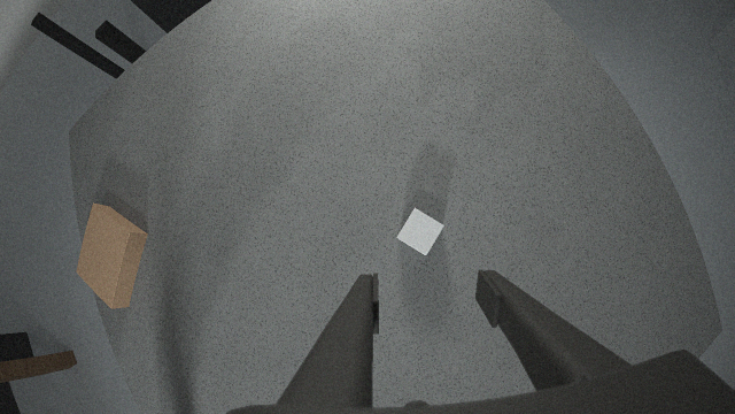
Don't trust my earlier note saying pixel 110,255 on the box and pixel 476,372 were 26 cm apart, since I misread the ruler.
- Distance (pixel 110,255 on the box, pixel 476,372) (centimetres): 52.2
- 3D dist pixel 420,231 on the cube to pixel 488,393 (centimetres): 21.1
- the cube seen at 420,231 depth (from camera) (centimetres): 32.4
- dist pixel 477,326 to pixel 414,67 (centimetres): 32.2
